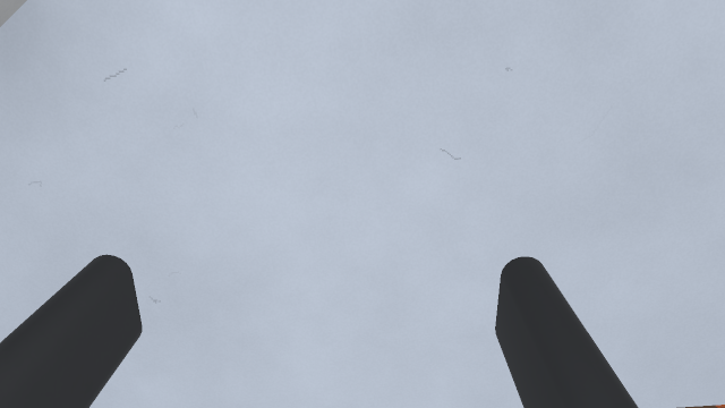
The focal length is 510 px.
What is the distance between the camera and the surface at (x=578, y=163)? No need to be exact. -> It's roughly 15cm from the lens.
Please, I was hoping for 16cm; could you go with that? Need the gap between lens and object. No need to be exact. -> Somewhere near 15cm.
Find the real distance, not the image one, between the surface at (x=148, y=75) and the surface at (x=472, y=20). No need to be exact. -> Roughly 9cm in a straight line.
